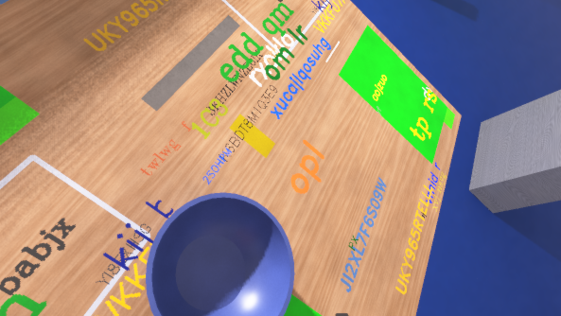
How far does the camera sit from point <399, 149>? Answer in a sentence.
The distance from the camera to point <399, 149> is 36 centimeters.
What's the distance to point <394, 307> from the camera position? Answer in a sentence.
Seen from the camera, point <394, 307> lies at a depth of 29 centimeters.
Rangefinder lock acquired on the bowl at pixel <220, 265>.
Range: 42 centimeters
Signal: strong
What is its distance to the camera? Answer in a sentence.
The distance from the camera to the bowl at pixel <220, 265> is 42 centimeters.
